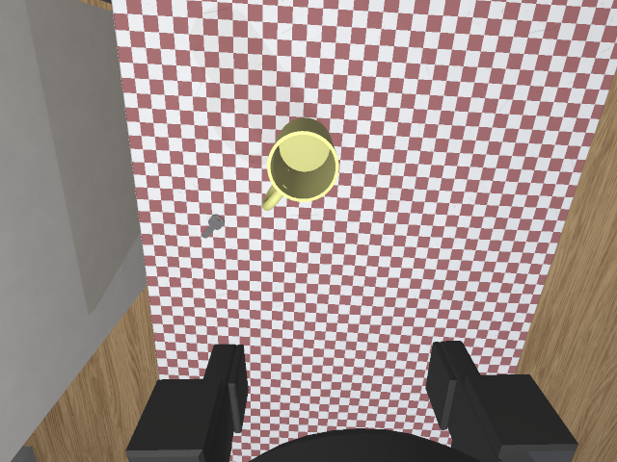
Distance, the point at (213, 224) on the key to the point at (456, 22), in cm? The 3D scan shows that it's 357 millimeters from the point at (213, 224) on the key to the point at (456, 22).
It's 35.7cm, as stated.

